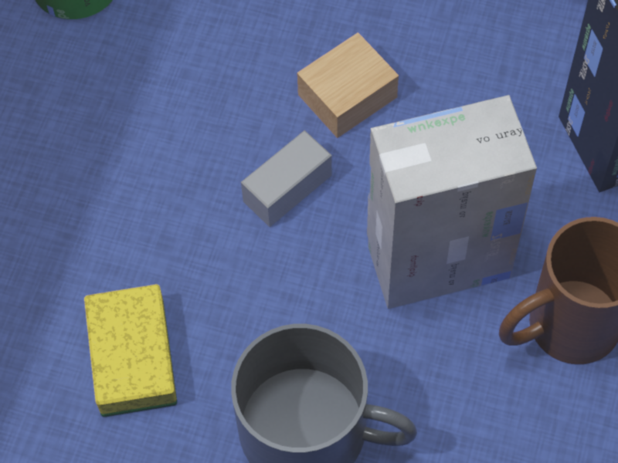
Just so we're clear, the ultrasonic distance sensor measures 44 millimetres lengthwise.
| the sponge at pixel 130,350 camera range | 1100 millimetres. |
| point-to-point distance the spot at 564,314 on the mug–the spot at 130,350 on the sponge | 309 millimetres. |
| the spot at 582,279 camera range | 1142 millimetres. |
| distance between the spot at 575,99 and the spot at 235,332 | 311 millimetres. |
